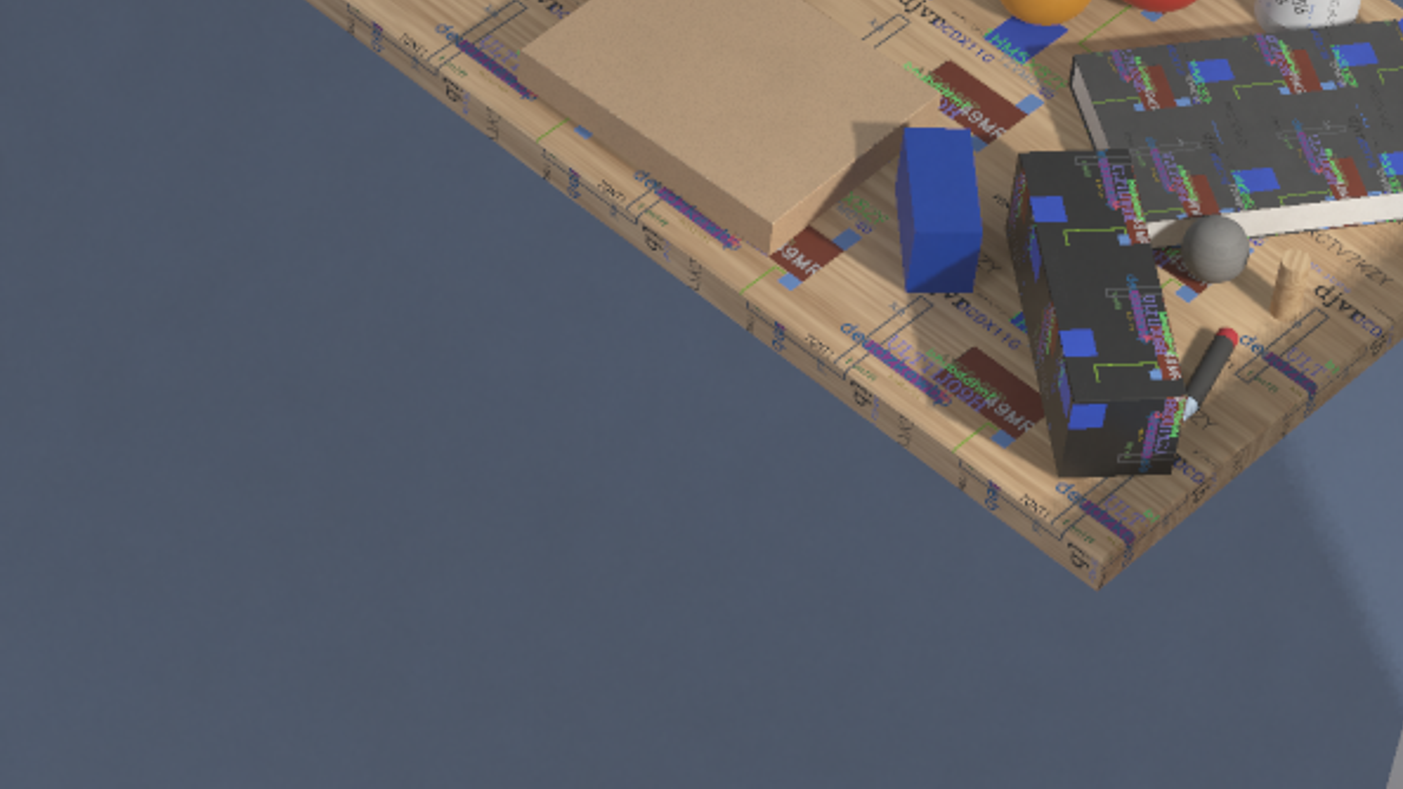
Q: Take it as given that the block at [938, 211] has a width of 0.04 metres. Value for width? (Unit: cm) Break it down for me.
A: Real span ≈ 4.0 cm (from the question)
No estimate is needed, so the answer is 4.0 cm.
